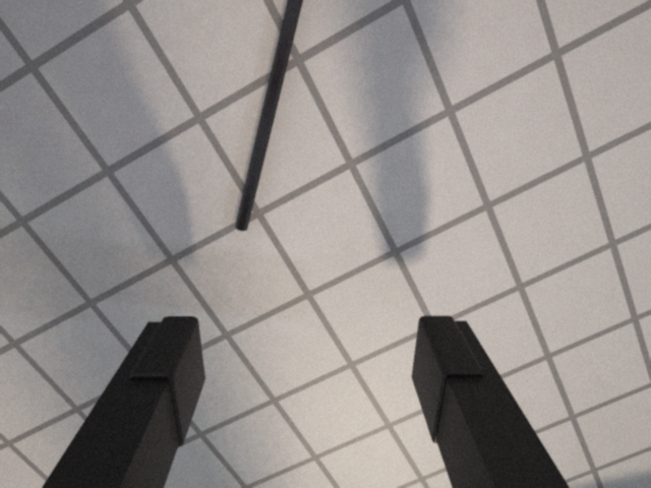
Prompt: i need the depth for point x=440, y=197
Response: 11.6 cm or so.

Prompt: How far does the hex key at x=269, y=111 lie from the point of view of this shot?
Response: 10.3 cm from the camera.

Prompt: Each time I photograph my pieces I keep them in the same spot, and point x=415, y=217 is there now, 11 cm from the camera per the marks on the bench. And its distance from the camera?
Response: From what you told me, 11 cm.

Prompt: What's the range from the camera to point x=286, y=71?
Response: It's 9.6 cm away.

